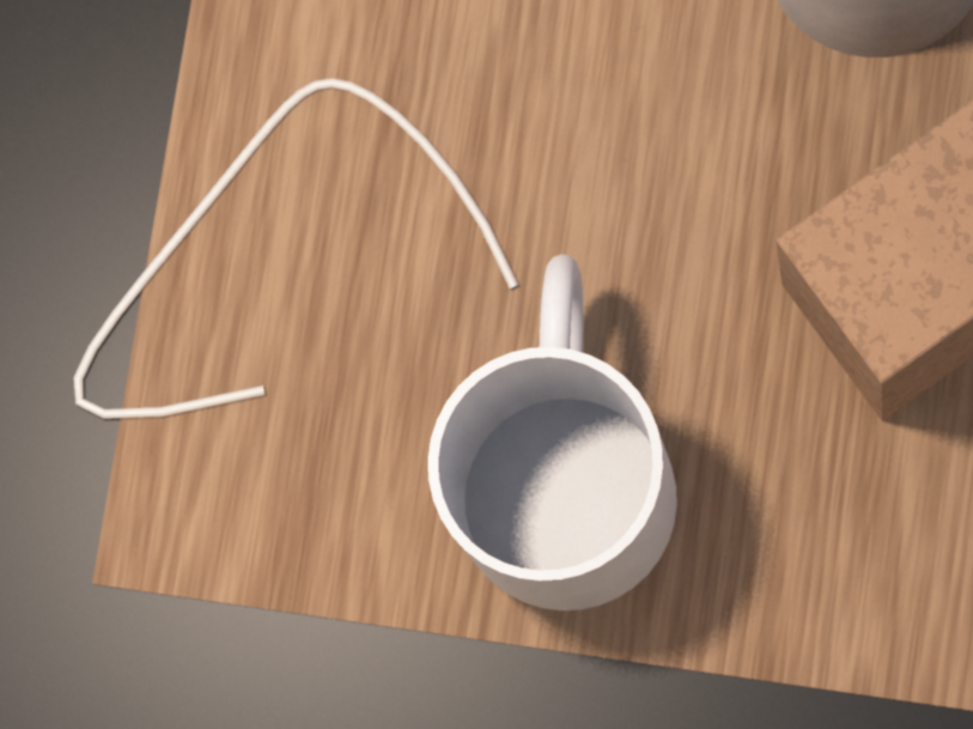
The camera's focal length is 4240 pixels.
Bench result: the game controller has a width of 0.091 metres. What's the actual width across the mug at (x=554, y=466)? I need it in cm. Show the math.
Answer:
Depth: about 132.2 cm
Endpoints: (434, 501), (641, 399)
Apparent span = sqrt((641 - 434)^2 + (501 - 399)^2) = 231 px
Actual span = depth * apparent span / focal length = 132.2 * 231 / 4240 = 7.2 cm
